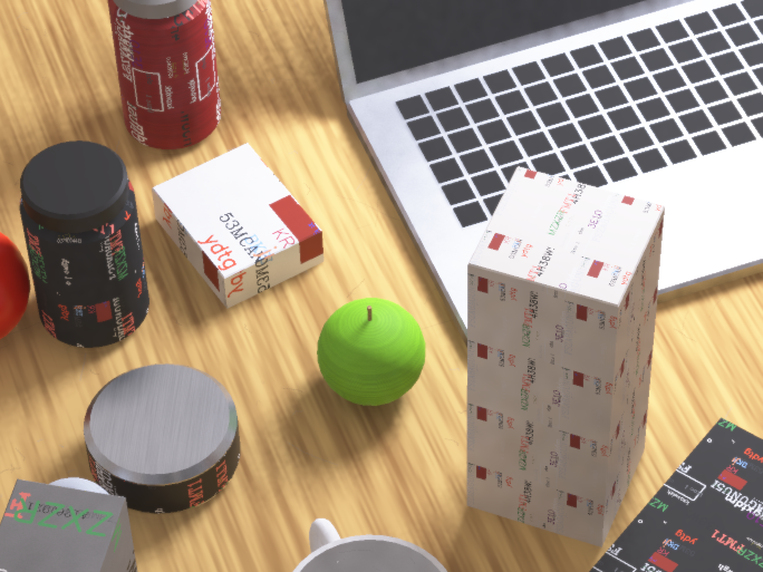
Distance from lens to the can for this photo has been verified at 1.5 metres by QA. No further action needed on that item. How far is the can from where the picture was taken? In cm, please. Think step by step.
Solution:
Distance from the camera ≈ 150.0 cm (given)
Answer: 150.0 cm
